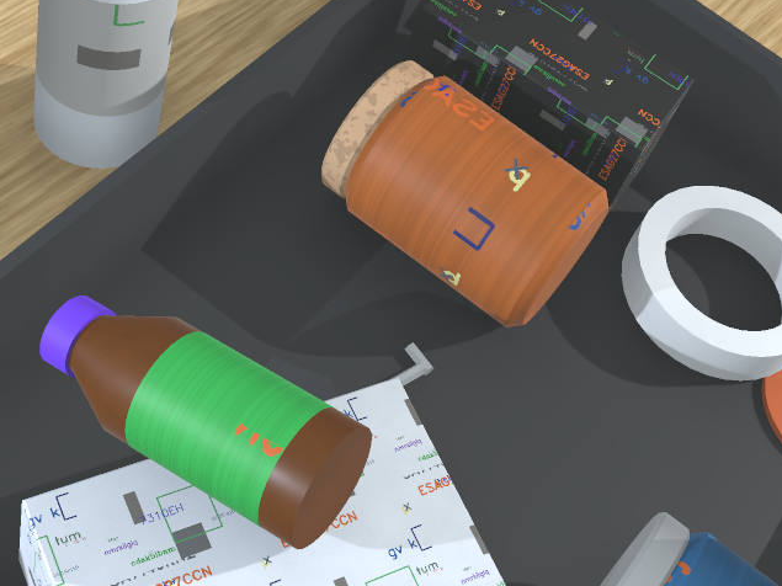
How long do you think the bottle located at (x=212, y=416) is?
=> 13.5 centimetres
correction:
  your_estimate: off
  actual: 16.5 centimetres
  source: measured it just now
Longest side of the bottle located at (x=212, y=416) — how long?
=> 16.5 centimetres
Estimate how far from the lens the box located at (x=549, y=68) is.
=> 85.3 centimetres
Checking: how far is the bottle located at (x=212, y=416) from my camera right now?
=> 62.3 centimetres
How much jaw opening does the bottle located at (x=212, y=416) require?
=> 6.1 centimetres
